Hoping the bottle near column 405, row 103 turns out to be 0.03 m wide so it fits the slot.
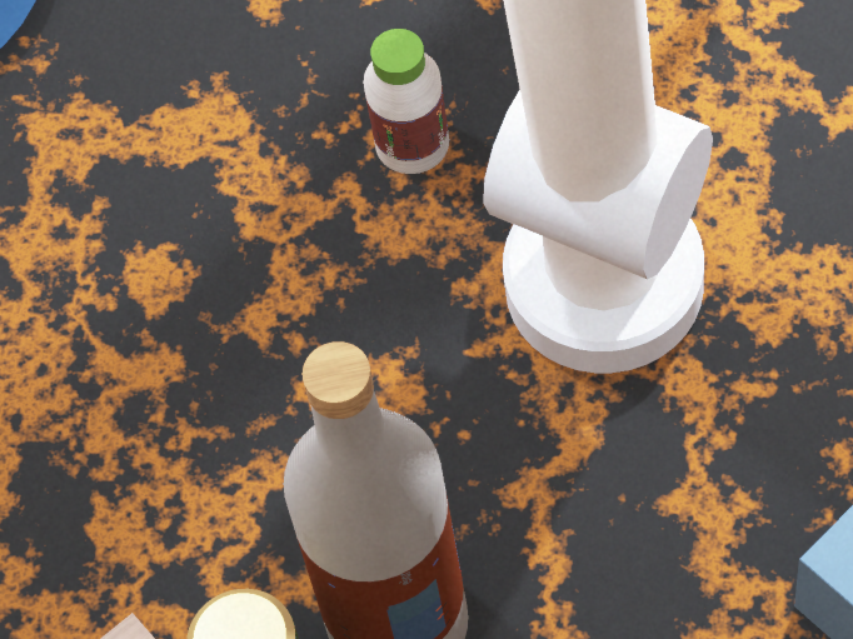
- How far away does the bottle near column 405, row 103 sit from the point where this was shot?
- Approx. 1.51 m.
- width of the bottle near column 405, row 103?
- Approx. 0.04 m.
